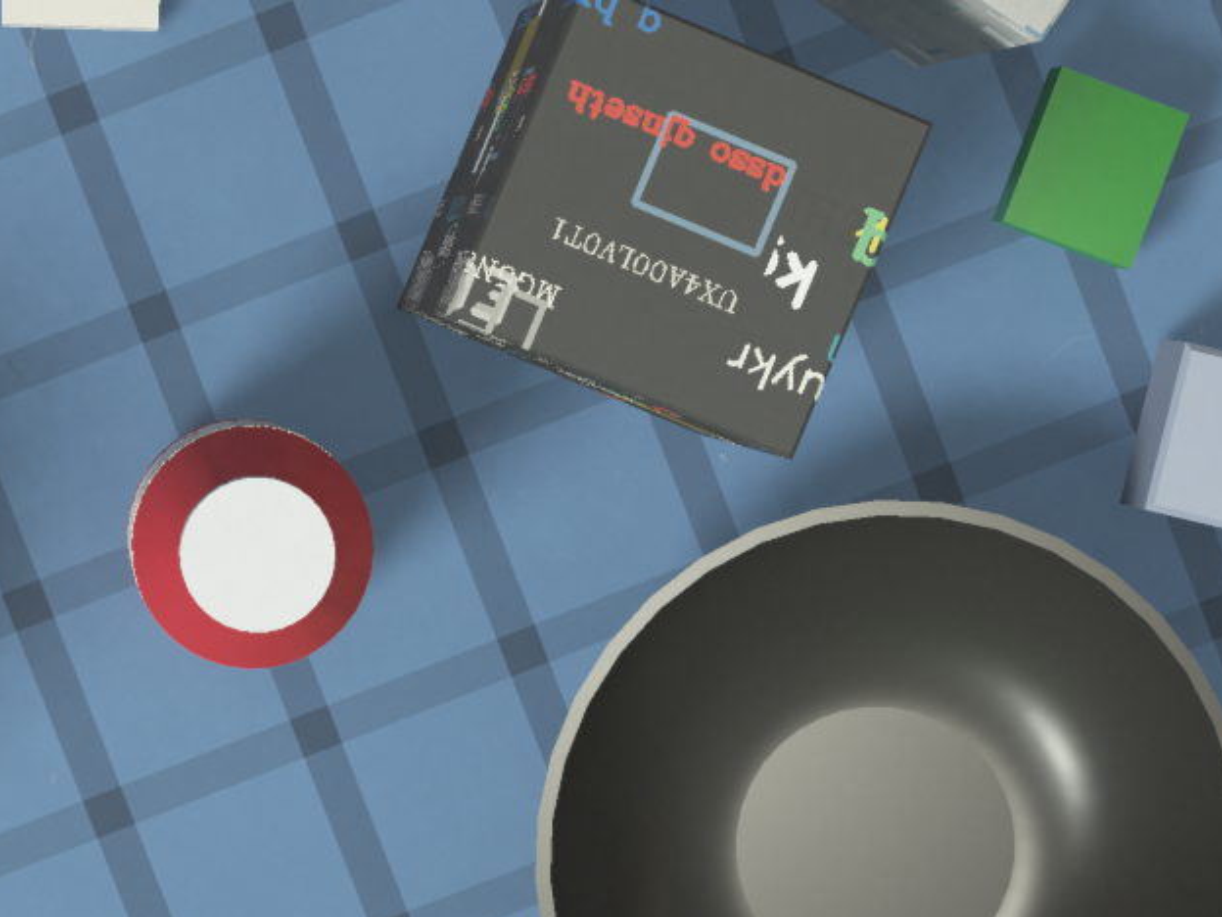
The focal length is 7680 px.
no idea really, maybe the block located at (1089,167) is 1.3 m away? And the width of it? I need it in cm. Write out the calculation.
Distance ≈ 158.1 cm
Endpoints: (1023, 142), (1159, 194)
Span in the image = √((1159 - 1023)² + (194 - 142)²) = 146 px
True span = distance · span in the image / focal length = 158.1 · 146 / 7680 = 3.0 cm
